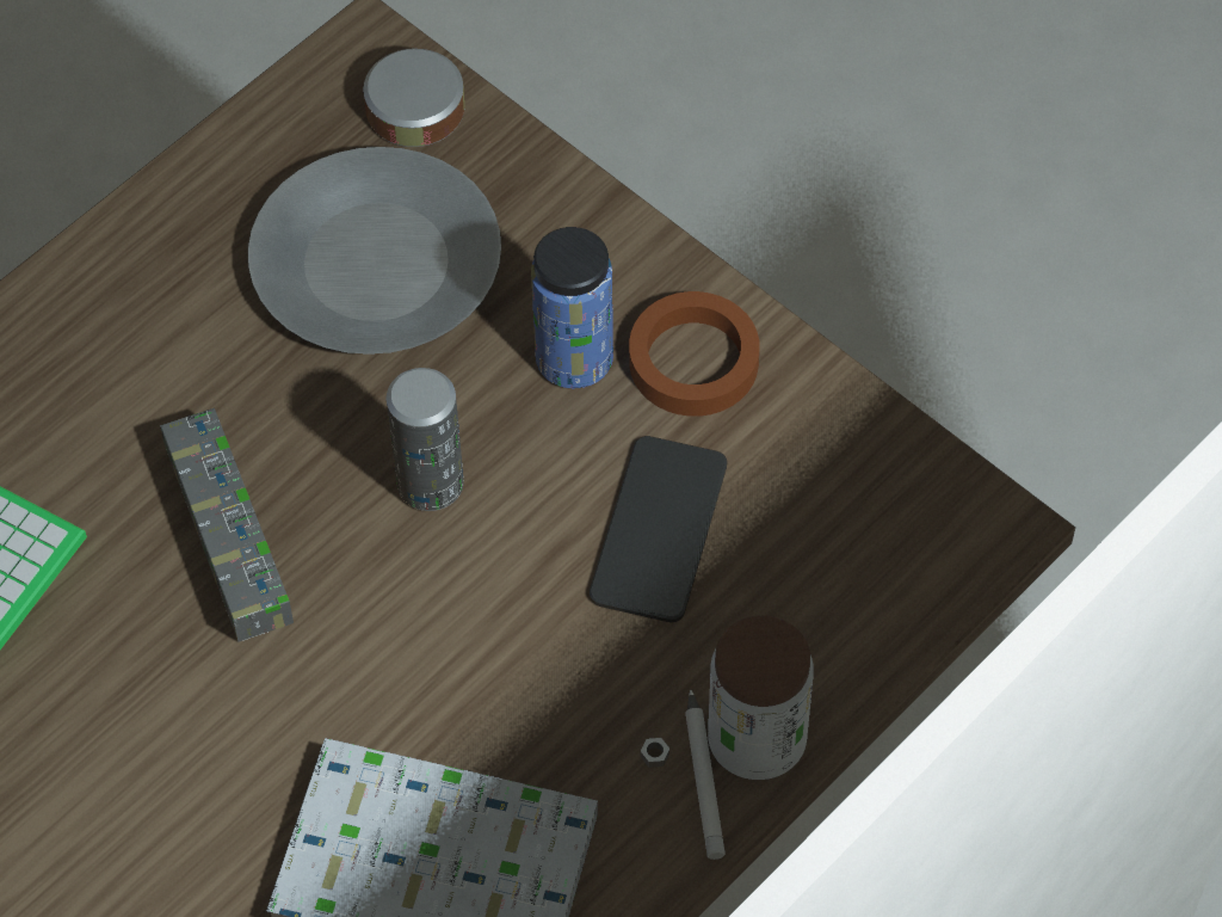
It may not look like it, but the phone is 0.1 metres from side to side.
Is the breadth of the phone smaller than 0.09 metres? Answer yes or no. no
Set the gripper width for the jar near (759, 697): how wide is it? 0.09 metres
